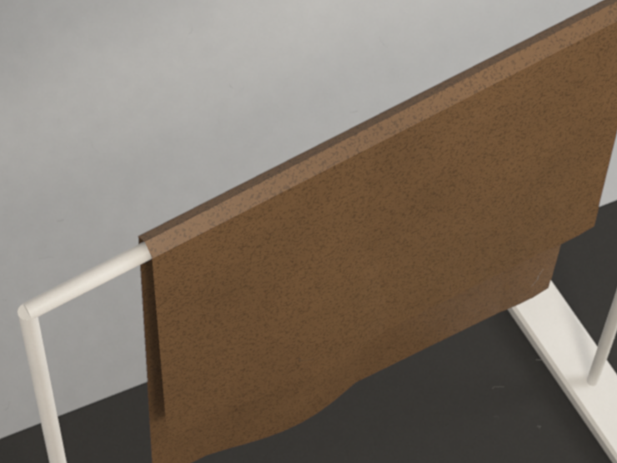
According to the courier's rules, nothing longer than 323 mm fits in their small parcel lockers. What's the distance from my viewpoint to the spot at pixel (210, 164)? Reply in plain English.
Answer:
2111 mm.
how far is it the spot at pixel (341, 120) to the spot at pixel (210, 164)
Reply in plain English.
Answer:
That's roughly 129 mm.
